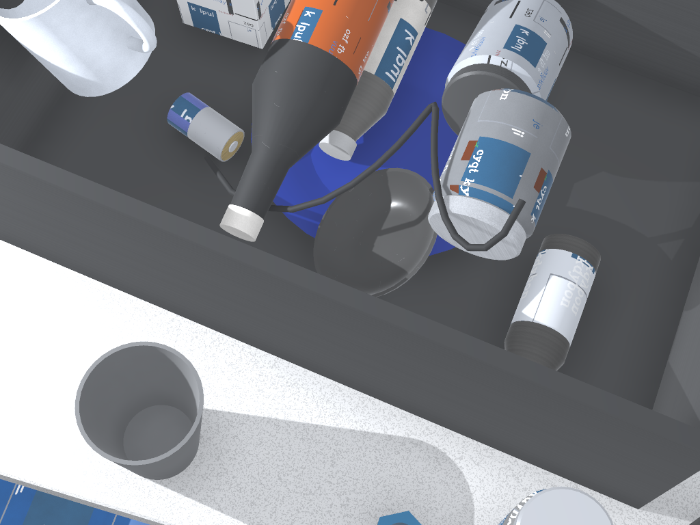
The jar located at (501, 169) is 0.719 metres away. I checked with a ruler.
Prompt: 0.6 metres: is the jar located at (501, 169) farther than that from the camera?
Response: Yep.

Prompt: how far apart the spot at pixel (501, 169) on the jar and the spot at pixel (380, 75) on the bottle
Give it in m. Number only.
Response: 0.192

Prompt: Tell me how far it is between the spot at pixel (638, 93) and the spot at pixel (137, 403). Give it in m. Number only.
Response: 0.53

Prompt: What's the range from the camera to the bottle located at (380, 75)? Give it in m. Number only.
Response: 0.866

